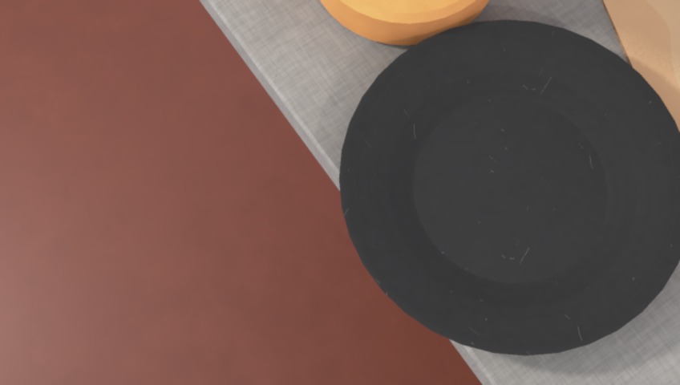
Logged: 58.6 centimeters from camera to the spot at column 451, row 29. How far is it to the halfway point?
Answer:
29.3 centimeters
